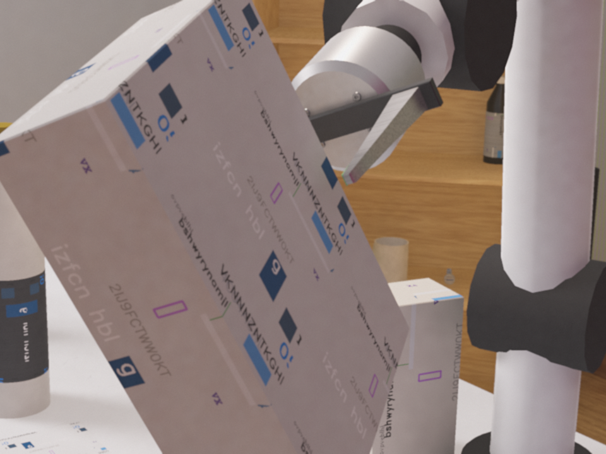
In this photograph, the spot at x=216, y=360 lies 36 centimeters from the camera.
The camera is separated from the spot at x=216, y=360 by 36 centimeters.
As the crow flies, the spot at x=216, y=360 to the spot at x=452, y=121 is 168.2 centimeters.
